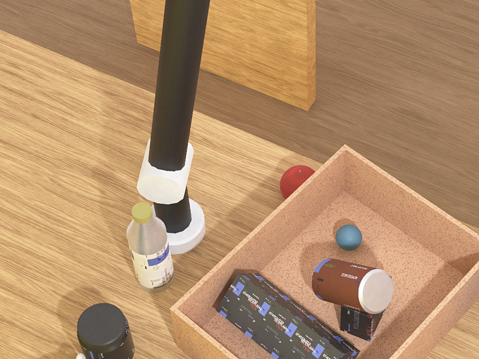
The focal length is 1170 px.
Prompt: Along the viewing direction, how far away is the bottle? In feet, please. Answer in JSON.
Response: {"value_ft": 5.8}

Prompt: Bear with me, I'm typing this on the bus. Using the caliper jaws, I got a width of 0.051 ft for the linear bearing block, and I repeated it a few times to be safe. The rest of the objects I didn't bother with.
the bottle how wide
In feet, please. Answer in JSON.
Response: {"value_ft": 0.2}

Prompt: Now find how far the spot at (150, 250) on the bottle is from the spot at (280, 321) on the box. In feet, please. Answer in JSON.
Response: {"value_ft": 0.7}

